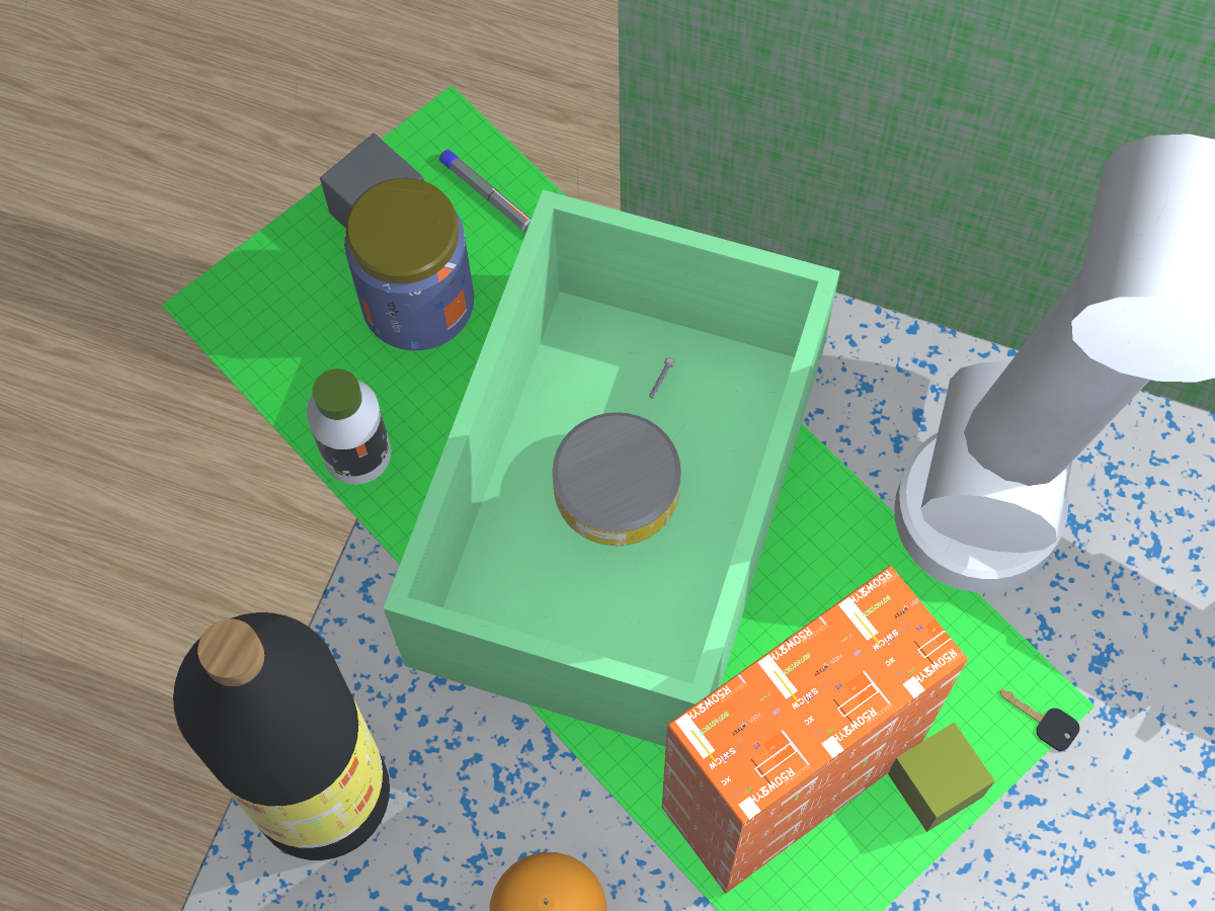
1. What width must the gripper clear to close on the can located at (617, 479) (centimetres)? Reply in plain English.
I'd say 8.3cm.
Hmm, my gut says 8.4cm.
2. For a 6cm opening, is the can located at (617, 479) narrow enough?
No.
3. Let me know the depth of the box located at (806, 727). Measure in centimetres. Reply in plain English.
The depth is 105.3cm.
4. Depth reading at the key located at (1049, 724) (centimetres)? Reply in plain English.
It's roughly 126cm from the lens.
